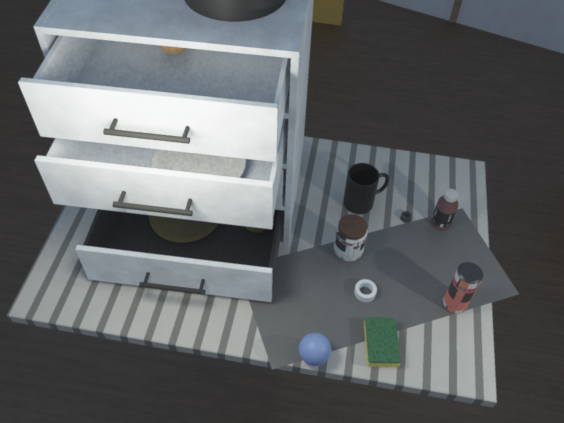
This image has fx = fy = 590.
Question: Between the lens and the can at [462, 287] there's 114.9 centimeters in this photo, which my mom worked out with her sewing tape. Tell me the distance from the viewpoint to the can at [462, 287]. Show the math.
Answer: Depth ≈ 114.9 cm, as given
Answer: 114.9 cm
